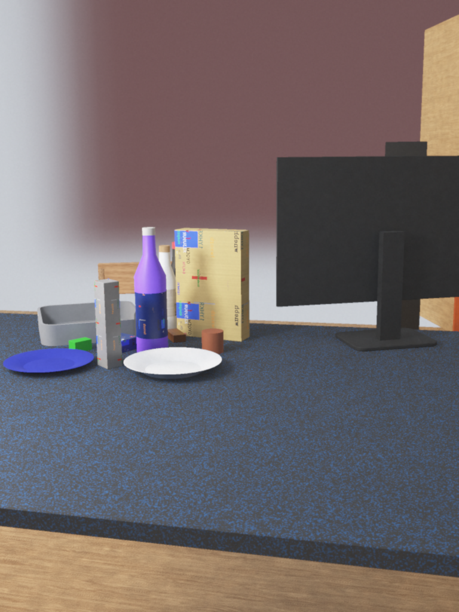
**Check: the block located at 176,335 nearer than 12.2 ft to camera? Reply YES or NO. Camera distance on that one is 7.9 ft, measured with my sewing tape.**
YES.

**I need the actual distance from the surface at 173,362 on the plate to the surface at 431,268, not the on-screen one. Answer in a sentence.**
The 3D distance between the surface at 173,362 on the plate and the surface at 431,268 comes to 3 ft.

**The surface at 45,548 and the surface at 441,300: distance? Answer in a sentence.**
In the real scene, the surface at 45,548 and the surface at 441,300 are separated by 18.7 ft, point to point.

